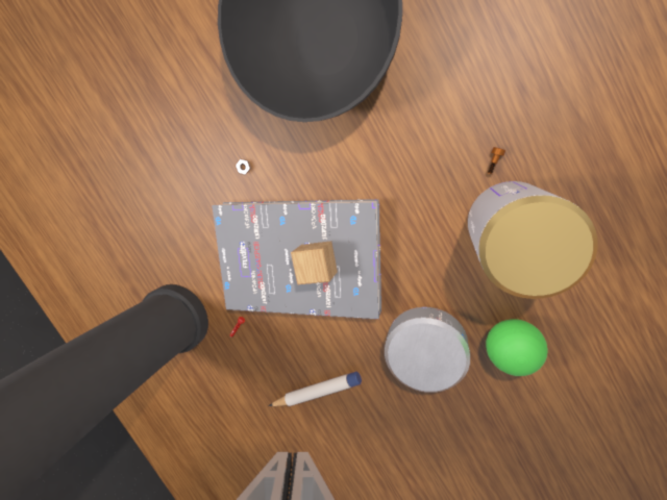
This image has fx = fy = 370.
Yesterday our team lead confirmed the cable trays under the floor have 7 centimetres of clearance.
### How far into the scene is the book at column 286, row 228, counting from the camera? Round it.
39 centimetres

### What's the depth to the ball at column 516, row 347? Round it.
34 centimetres

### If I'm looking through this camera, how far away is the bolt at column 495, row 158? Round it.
34 centimetres

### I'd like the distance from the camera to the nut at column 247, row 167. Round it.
40 centimetres

